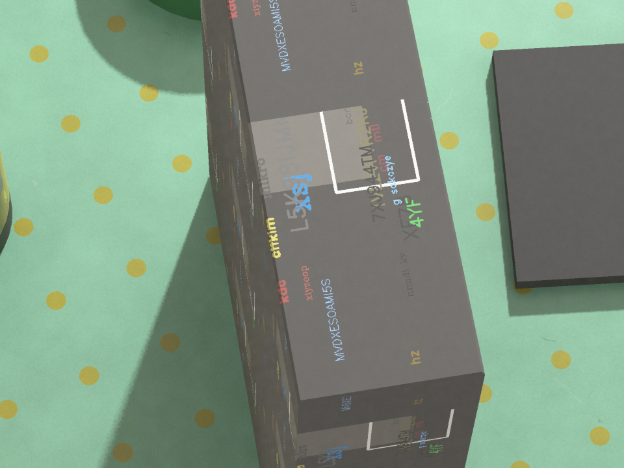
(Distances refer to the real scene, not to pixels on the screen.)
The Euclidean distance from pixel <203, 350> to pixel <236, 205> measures 16 cm.
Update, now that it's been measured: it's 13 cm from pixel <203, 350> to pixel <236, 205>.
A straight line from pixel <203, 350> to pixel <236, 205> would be 13 cm long.
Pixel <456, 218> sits 92 cm from the camera.
